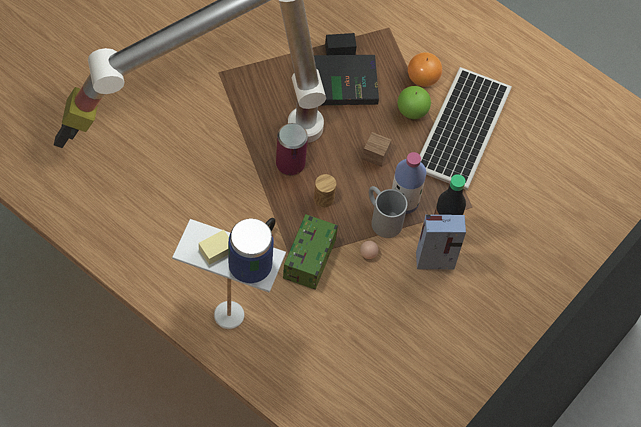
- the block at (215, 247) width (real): 0.06 m
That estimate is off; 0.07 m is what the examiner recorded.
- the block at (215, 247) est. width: 0.07 m
